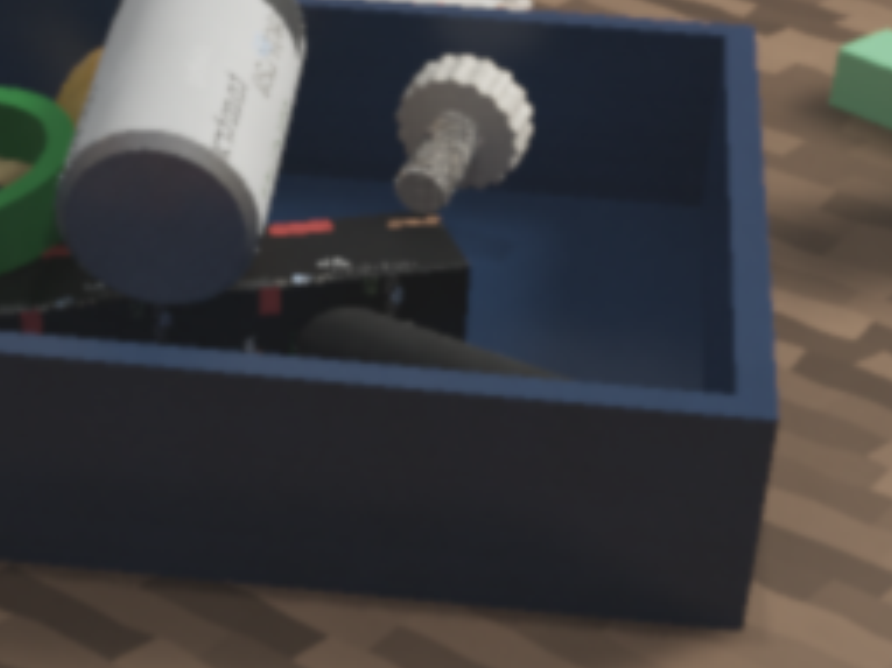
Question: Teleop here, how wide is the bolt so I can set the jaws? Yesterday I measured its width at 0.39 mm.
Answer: About 50 mm, going by the photo. Is 0.39 mm a typo?

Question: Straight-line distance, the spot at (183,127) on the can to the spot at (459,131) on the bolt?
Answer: 161 mm

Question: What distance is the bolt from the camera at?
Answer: 840 mm

